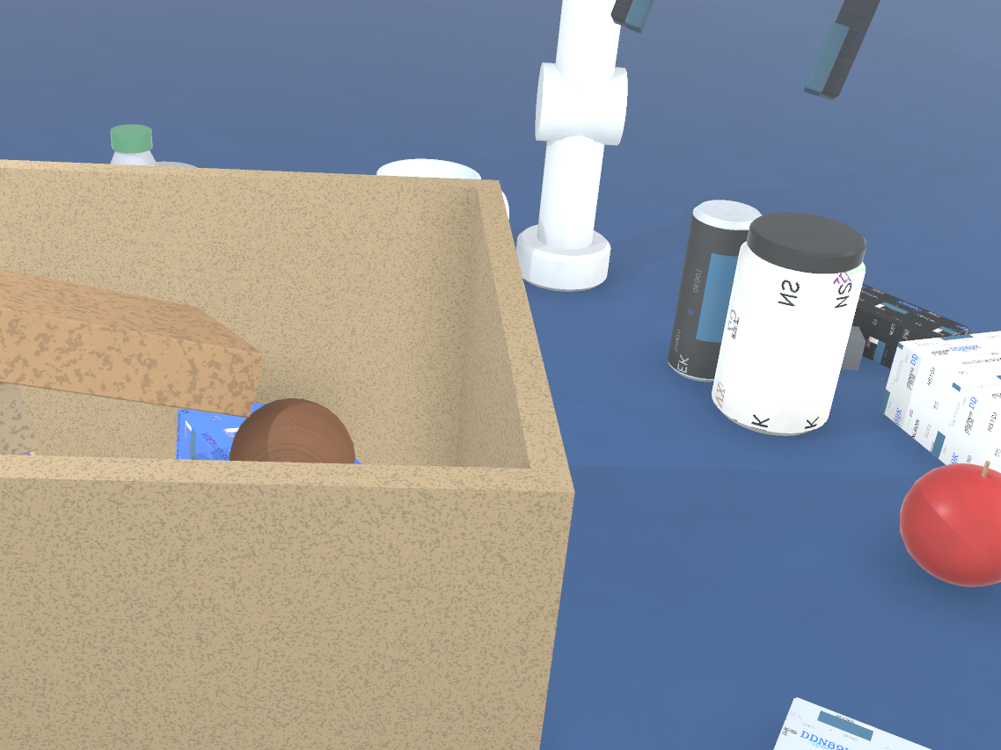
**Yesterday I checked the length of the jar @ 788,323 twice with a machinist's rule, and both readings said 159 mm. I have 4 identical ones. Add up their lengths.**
636 mm

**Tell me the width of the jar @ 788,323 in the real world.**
83 mm

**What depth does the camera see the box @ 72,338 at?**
472 mm

